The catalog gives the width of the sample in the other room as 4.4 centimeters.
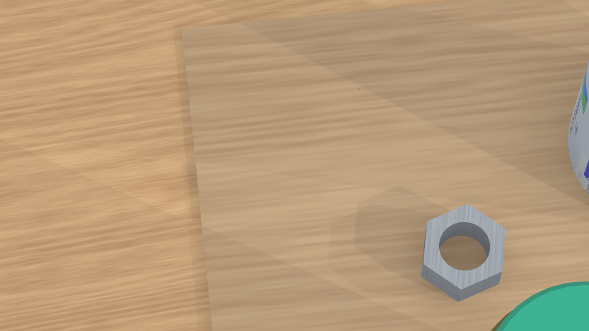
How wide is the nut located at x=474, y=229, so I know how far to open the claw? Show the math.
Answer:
Depth ≈ 84.8 cm
Edges: (423, 249), (503, 256)
Size in the image = sqrt((503 - 423)^2 + (256 - 249)^2) = 80 px
Focal length ≈ 2090 px
Physical size = depth * size in the image / focal length = 84.8 * 80 / 2090 = 3.2 cm
